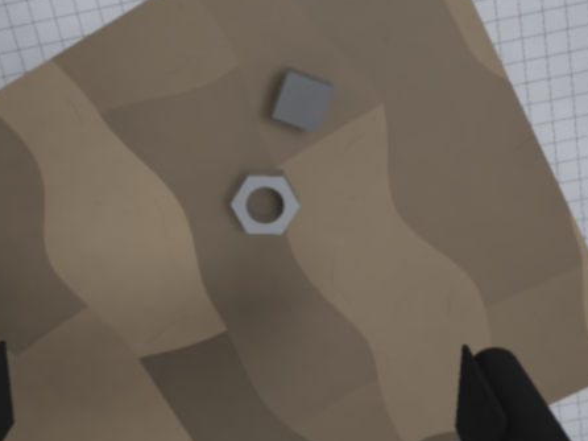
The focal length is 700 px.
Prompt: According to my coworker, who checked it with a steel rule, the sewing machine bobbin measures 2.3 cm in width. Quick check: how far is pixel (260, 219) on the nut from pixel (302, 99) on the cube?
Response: Somewhere around 5.8 cm.

